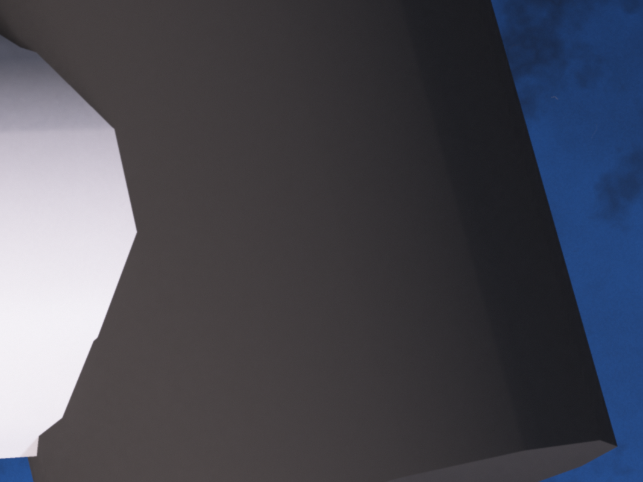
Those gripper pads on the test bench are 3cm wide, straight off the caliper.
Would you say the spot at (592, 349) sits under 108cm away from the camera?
yes
